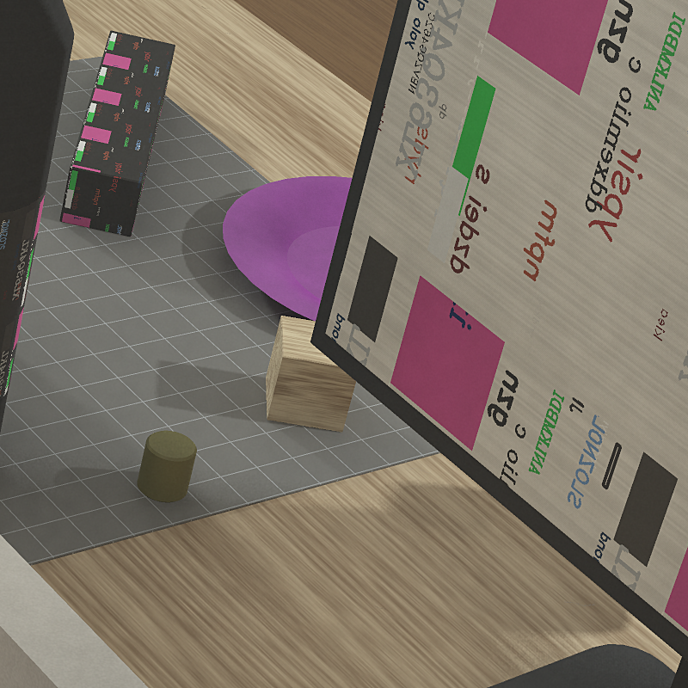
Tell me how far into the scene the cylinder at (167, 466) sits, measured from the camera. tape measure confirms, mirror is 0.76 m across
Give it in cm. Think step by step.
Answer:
Physical size ~ 3.5 cm
Opposite edges: (158, 500), (174, 431)
Apparent size = sqrt((174 - 158)**2 + (500 - 431)**2) = 71 px
Focal length ~ 2630 px
Depth = focal length * physical size / apparent size = 2630 * 3.5 / 71 = 129.6 cm
